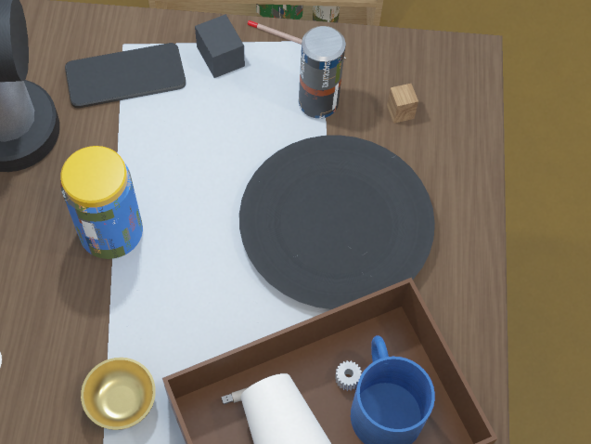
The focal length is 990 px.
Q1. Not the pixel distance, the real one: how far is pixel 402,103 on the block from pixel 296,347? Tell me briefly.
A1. approx 0.349 m

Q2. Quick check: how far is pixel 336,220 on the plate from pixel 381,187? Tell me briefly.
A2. About 0.075 m apart.

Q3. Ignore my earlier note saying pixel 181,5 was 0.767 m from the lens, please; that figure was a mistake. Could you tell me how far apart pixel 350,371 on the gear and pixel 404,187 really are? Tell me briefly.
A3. Looks like 0.254 m.

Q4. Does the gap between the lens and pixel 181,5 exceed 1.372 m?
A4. Yes

